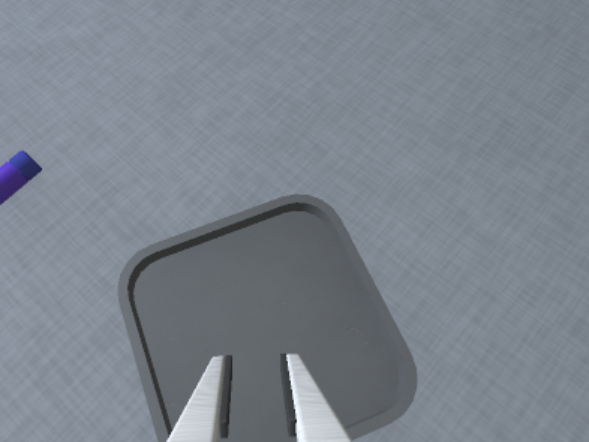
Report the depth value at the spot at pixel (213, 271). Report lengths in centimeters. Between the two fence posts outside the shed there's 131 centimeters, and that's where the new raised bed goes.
21 cm
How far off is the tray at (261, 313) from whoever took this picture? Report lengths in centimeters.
20.2 cm
